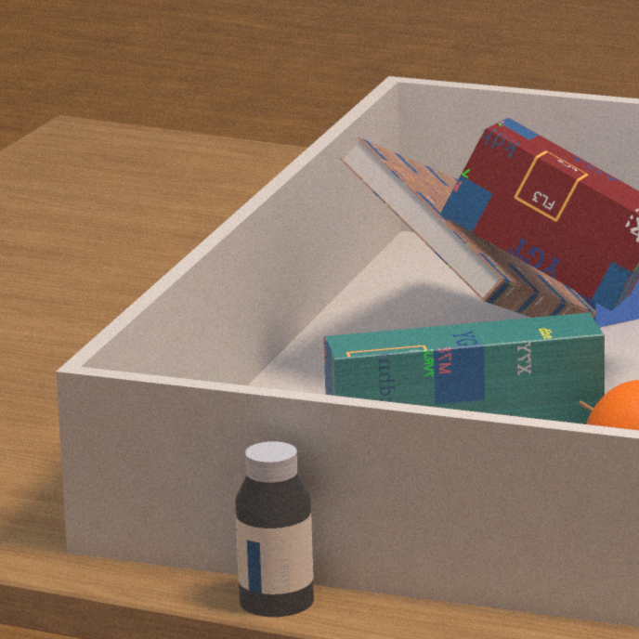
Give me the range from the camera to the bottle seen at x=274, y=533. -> 2.2 m
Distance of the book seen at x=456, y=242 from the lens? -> 2.4 m
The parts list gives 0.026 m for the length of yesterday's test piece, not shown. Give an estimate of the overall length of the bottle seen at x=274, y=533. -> 0.1 m
